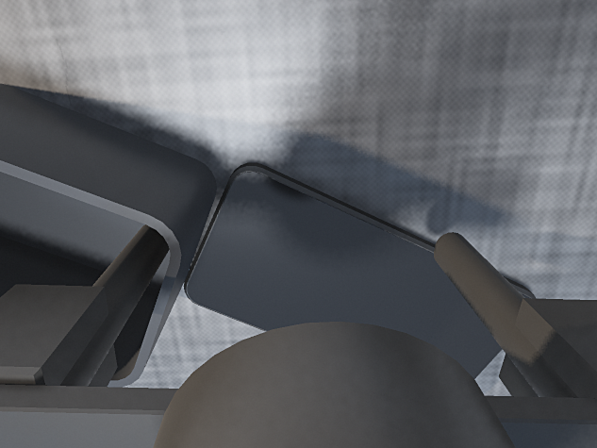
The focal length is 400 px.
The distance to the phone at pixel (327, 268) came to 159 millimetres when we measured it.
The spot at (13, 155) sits 97 millimetres from the camera.
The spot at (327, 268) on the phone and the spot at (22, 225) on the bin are 124 millimetres apart.
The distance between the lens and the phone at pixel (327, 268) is 159 millimetres.
